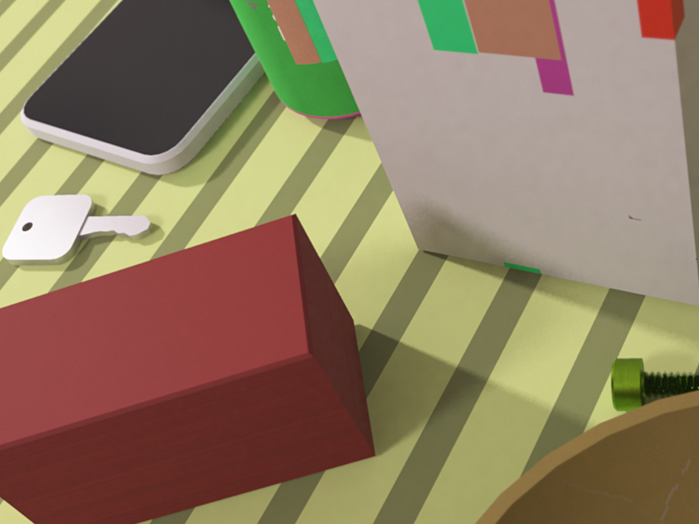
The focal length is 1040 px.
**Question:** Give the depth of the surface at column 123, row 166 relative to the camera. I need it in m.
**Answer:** approximately 0.331 m

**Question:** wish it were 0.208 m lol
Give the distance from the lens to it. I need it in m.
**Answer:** approximately 0.331 m

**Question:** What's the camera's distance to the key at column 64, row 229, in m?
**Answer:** approximately 0.316 m

